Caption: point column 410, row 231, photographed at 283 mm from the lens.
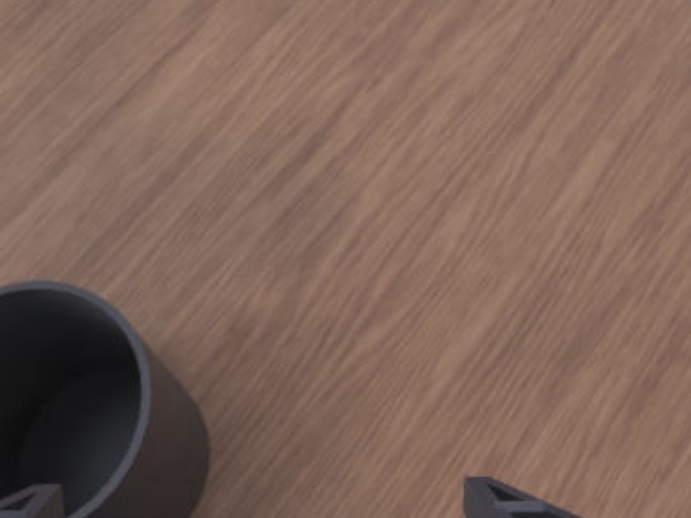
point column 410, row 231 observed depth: 283 mm.
